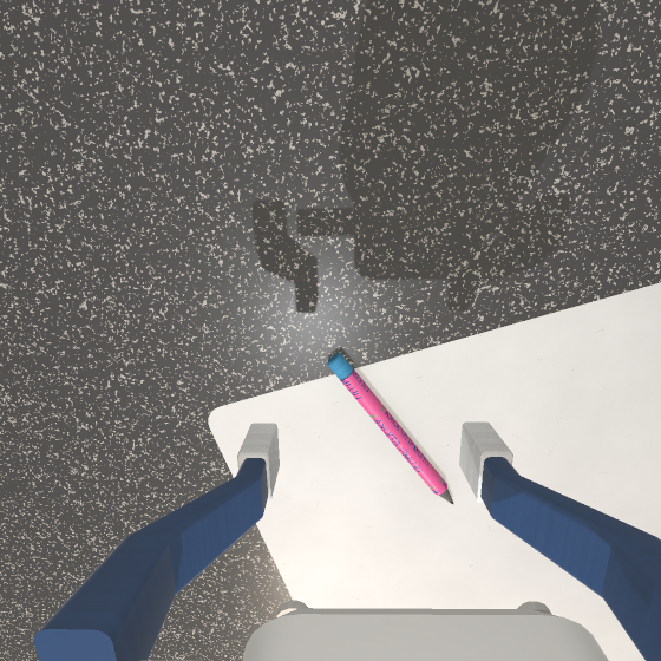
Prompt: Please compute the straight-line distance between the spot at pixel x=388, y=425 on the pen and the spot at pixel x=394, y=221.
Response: Approximately 0.117 metres.

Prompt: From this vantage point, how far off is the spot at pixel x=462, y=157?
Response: Approximately 0.191 metres.

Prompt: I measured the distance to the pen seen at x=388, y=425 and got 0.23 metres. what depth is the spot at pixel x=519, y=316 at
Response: Approximately 0.217 metres.

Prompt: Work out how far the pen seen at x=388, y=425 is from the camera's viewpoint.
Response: 0.23 metres.

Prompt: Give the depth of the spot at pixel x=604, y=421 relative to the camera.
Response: Approximately 0.238 metres.

